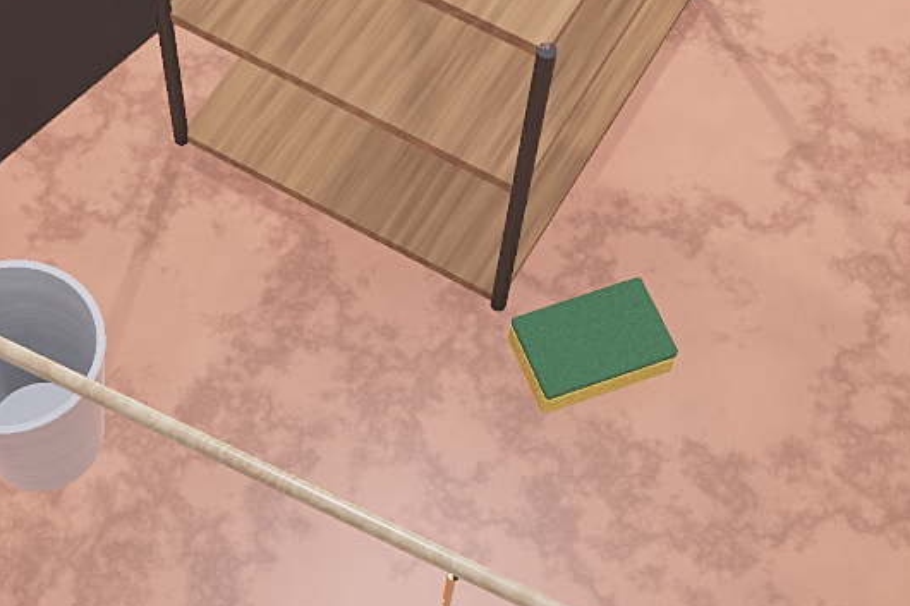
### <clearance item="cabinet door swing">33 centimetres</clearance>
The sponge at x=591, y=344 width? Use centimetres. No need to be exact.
The physical width of the sponge at x=591, y=344 comes out to 6 centimetres.

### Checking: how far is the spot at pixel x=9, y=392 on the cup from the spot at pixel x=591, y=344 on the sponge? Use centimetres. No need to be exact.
The vector from the spot at pixel x=9, y=392 on the cup to the spot at pixel x=591, y=344 on the sponge has a length of 43 centimetres.

